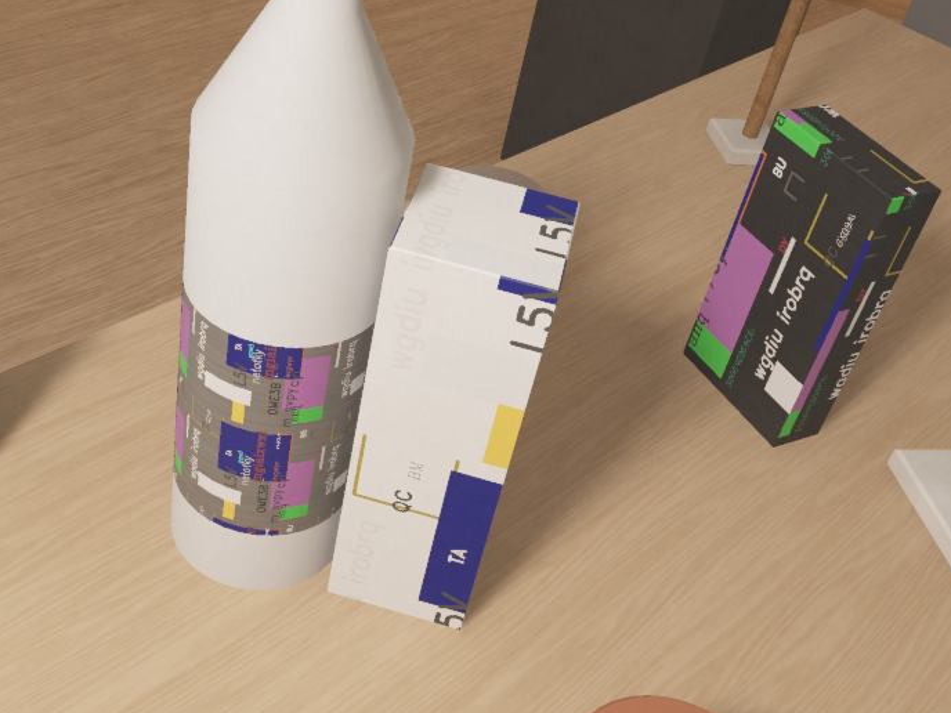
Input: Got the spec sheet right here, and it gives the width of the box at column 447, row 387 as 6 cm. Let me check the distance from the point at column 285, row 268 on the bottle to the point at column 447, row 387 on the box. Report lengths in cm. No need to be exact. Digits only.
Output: 8
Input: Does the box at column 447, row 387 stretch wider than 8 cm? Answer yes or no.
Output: no
